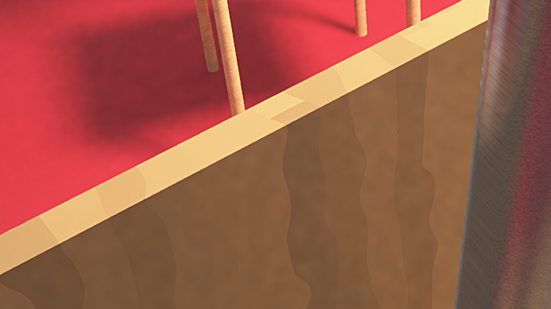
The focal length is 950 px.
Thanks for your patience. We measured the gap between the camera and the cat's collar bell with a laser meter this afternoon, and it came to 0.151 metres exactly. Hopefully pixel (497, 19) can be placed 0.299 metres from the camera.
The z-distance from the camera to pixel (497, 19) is 0.224 metres.
